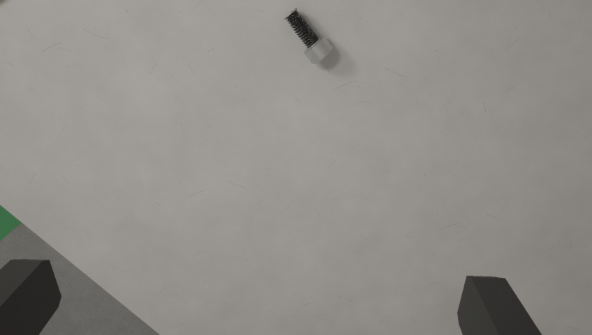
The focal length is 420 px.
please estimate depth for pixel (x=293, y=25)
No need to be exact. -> 11 in.
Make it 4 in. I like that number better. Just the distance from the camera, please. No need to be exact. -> 11 in.
